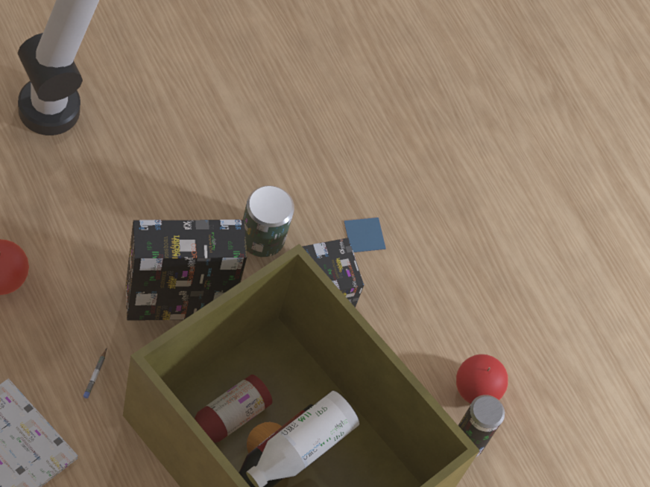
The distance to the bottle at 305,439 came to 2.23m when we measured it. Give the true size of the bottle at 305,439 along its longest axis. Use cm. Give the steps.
Depth = 223.0 cm (given)
Opposite edges: (252, 481), (349, 405)
Size in pixels = sqrt((349 - 252)**2 + (481 - 405)**2) = 123 px
Focal length ~ 1600 px
Actual size = depth * size in pixels / focal length = 223.0 * 123 / 1600 = 17.1 cm
